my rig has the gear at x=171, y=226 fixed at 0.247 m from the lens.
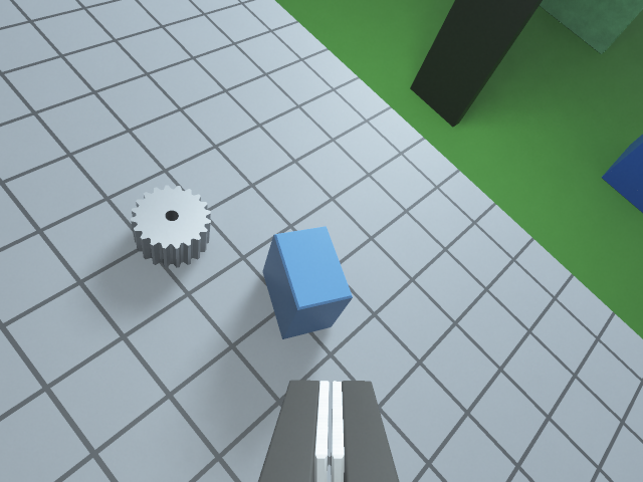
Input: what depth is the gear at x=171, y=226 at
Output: It's 0.247 m, as stated.
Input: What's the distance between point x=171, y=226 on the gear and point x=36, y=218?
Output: Straight line: 0.073 m.
